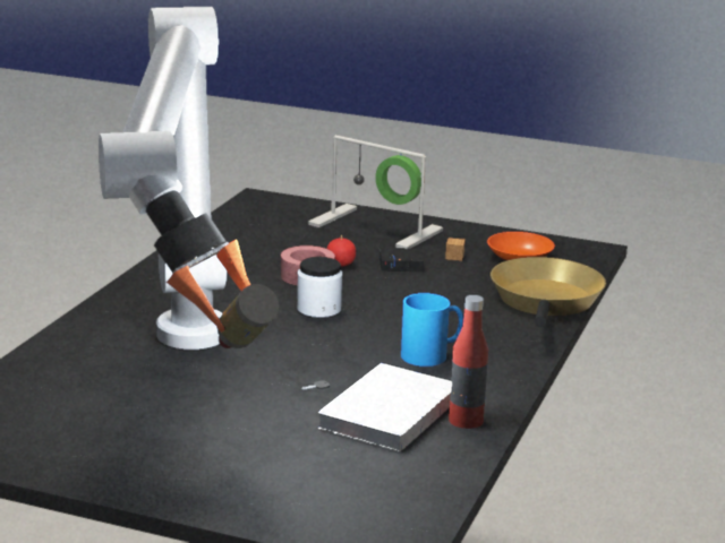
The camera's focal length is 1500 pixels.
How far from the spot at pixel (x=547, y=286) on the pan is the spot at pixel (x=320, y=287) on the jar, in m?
about 0.53 meters
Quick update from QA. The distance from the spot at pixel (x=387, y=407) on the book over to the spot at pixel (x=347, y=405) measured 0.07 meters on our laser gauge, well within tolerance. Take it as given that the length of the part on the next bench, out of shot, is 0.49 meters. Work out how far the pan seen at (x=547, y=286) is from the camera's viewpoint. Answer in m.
about 3.18 meters
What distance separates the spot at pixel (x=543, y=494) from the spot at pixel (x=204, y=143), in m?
about 1.85 meters
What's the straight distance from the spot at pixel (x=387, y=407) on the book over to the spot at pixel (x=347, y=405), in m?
0.07 meters
